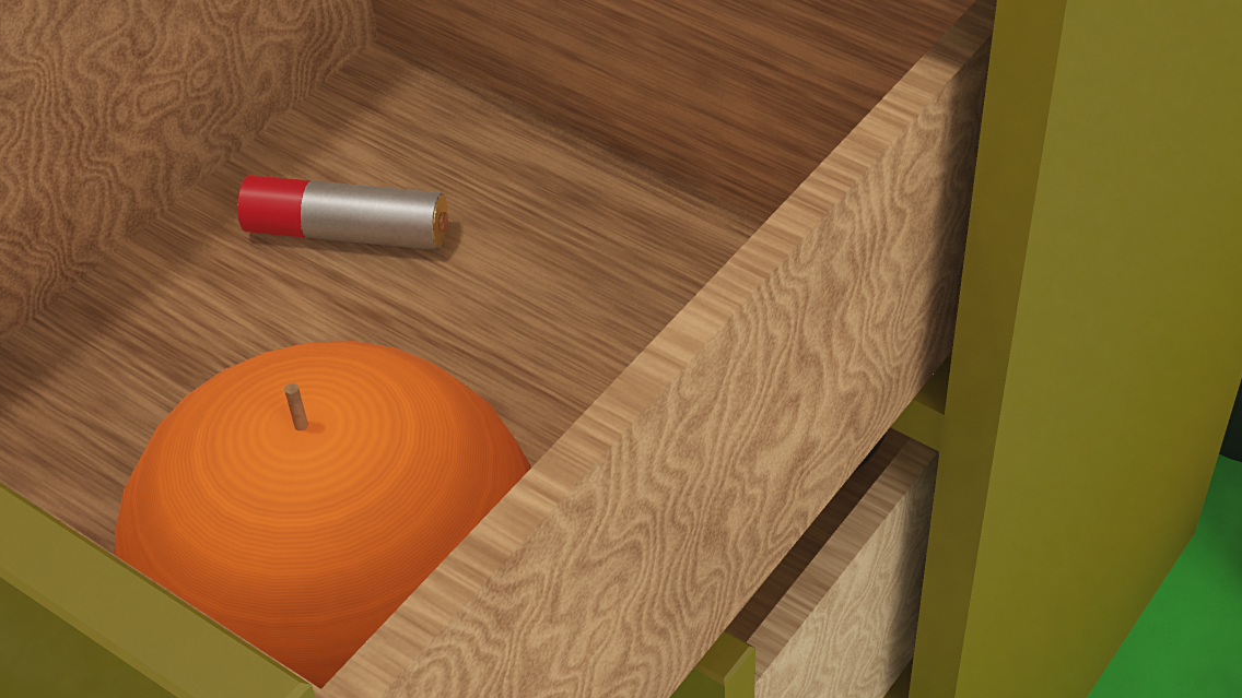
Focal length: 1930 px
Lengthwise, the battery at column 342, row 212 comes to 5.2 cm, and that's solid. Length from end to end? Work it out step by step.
Real size = 5.2 cm (given)
There's nothing to calculate: the length is 5.2 cm.
